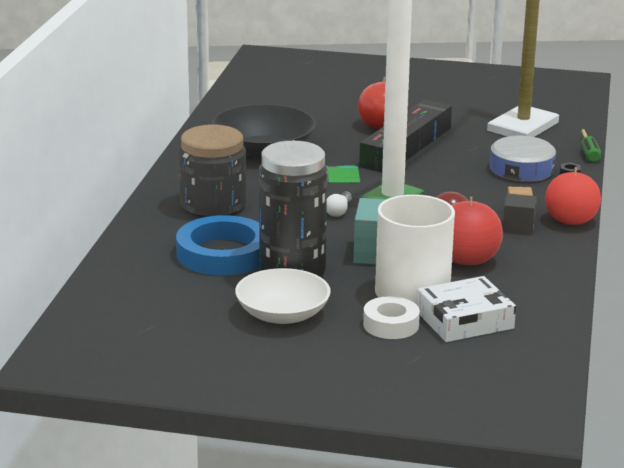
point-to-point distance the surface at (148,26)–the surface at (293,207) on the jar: 2.3 feet
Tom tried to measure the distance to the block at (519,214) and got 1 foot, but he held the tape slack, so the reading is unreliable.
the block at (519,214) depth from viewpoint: 6.1 feet
